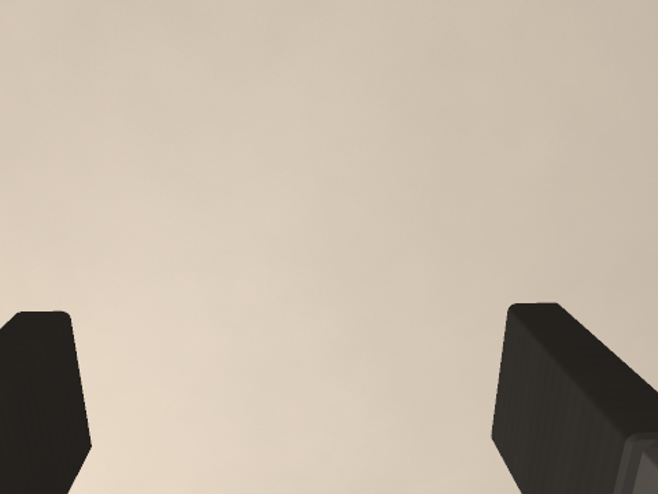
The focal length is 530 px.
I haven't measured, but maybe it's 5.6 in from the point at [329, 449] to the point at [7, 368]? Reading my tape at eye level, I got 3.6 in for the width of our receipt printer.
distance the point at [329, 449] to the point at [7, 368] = 6.9 in
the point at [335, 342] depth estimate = 8.1 in
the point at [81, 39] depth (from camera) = 6.4 in
